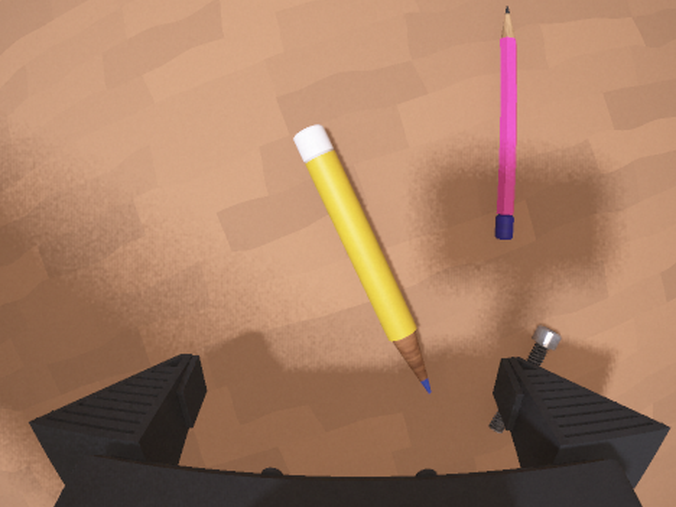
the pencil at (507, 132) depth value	169 millimetres
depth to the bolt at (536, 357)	178 millimetres
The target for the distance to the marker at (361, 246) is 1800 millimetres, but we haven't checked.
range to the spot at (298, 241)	183 millimetres
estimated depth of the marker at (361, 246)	170 millimetres
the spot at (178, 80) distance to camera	177 millimetres
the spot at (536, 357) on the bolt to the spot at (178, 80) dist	198 millimetres
